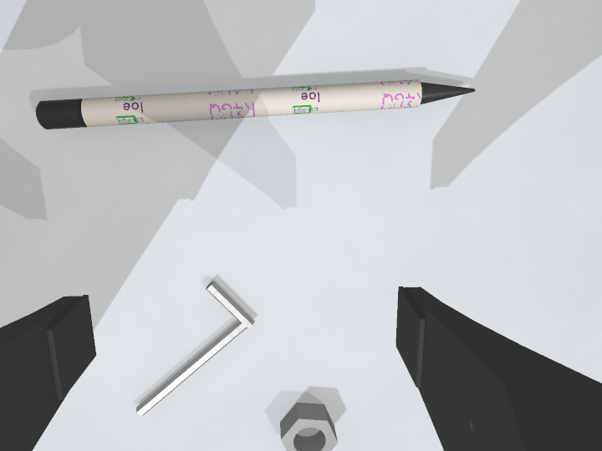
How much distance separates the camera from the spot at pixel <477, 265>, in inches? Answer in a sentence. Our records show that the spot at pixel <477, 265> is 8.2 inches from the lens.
Seen from the camera, the spot at pixel <477, 265> lies at a depth of 8.2 inches.
